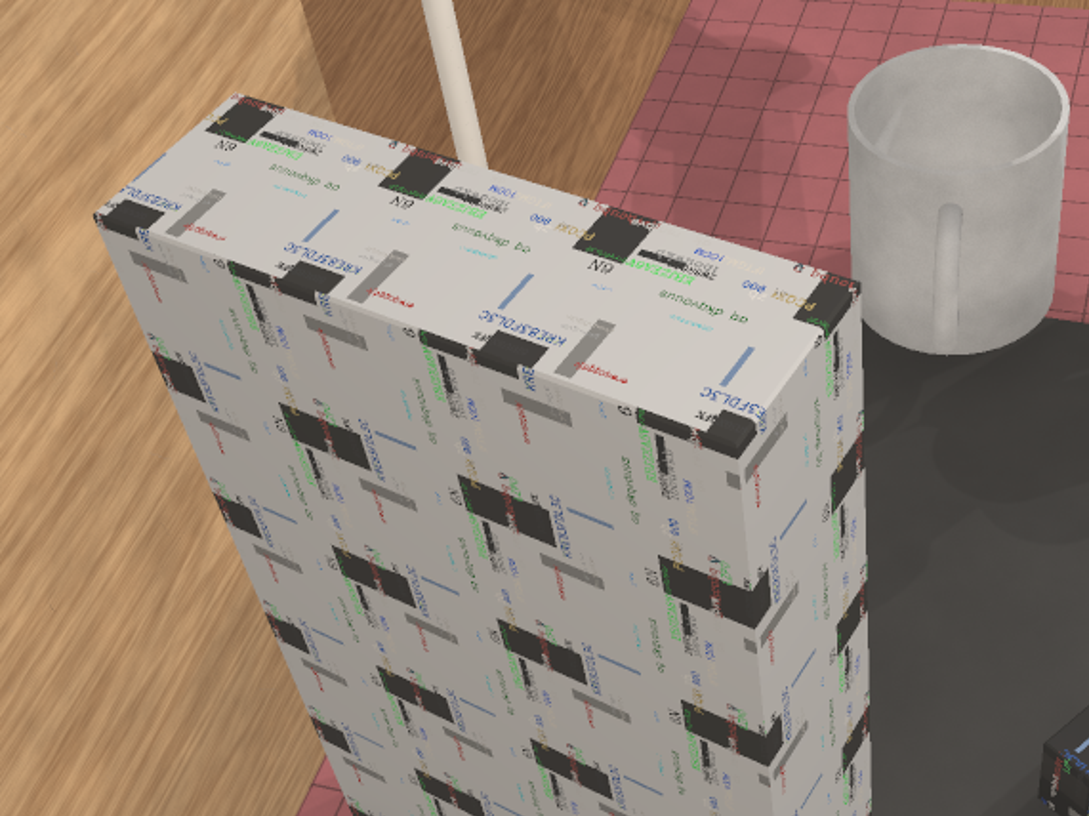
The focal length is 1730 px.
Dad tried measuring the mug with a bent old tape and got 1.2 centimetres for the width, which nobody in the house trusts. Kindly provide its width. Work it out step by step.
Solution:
Distance from the camera ~ 73.5 cm
Edge pixels: (851, 199), (1061, 199)
Apparent size = 1061 - 851 = 210 px
Actual size = distance from the camera * apparent size / focal length = 73.5 * 210 / 1730 = 8.9 cm
